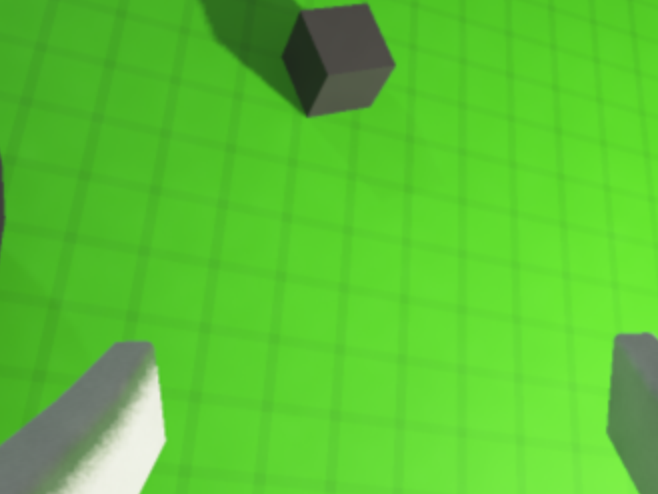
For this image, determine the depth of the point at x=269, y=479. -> 10 in
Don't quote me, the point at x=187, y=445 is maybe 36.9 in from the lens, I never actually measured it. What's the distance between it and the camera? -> 9.9 in
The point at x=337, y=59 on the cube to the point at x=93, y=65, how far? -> 3.4 in
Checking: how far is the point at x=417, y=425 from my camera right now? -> 10.9 in
